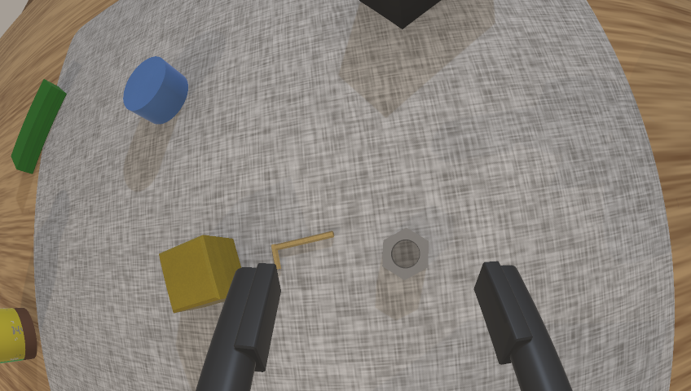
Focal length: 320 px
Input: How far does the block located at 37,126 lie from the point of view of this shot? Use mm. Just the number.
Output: 210
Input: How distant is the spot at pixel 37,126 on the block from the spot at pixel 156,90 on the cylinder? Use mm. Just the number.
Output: 202
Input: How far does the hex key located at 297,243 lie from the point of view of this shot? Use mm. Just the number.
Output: 149
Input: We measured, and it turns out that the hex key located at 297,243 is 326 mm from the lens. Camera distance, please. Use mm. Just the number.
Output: 326
